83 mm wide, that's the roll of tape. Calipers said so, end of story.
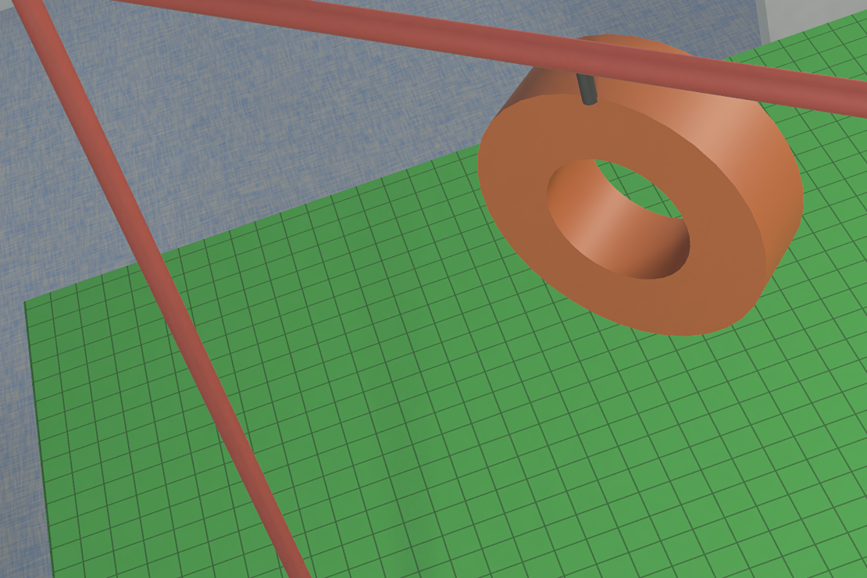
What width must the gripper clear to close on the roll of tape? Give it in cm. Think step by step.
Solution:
Real size ≈ 8.3 cm (from the question)
Answer: 8.3 cm
